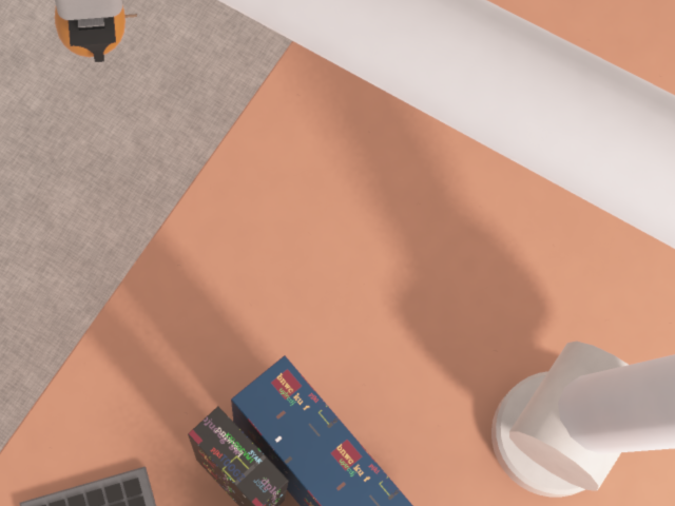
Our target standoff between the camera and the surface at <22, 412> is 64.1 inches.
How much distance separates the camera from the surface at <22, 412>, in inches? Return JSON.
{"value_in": 77.4}
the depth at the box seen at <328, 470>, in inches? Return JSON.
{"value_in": 47}
